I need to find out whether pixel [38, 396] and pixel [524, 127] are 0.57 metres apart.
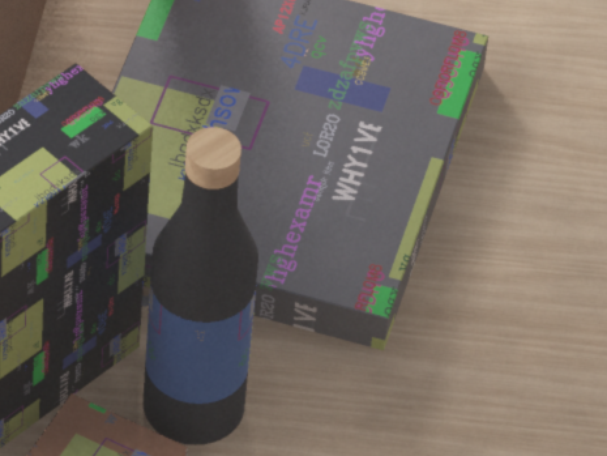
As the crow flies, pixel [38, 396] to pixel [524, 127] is 0.38 metres.
